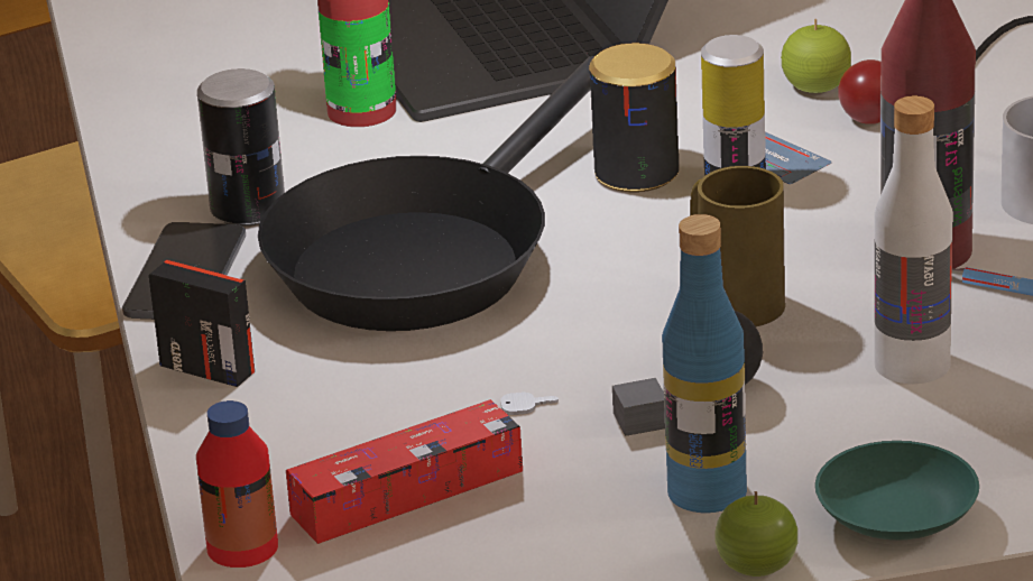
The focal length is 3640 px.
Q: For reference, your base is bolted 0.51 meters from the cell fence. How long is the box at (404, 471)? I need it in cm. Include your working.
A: Distance from the camera ≈ 274.1 cm
Edges: (289, 510), (520, 431)
Size in pixels = sqrt((520 - 289)^2 + (510 - 431)^2) = 244 px
Physical size = distance from the camera * size in pixels / focal length = 274.1 * 244 / 3640 = 18.4 cm
